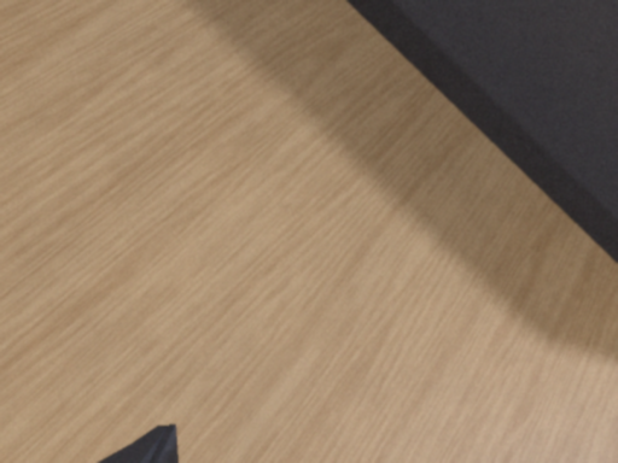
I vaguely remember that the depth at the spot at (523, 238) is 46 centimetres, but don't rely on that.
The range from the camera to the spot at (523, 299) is 44.1 centimetres.
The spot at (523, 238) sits 46.6 centimetres from the camera.
